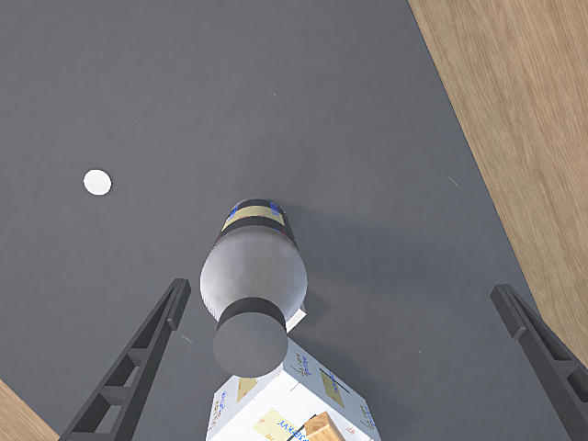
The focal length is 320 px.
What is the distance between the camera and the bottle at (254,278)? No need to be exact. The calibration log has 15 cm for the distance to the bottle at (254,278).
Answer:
15 cm.
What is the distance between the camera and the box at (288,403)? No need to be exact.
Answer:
About 28 cm.
